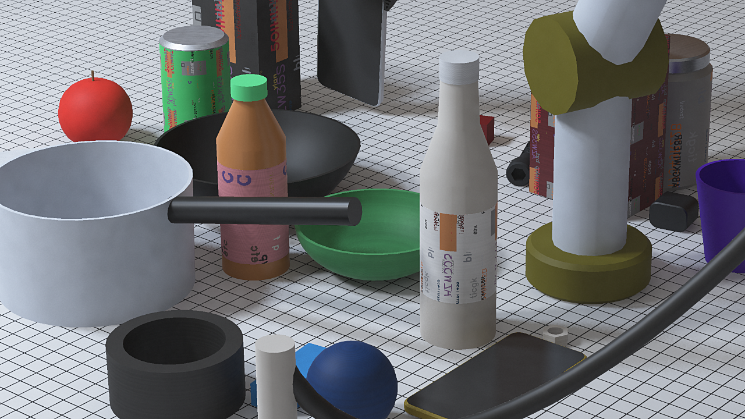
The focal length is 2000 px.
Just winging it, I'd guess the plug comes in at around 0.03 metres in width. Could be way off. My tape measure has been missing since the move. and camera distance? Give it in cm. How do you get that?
Actual size ≈ 4.3 cm
Opposite edges: (649, 207), (697, 216)
Size in the image = sqrt((697 - 649)^2 + (216 - 207)^2) = 49 px
Depth = focal length * actual size / size in the image = 2000 * 4.3 / 49 = 175.5 cm
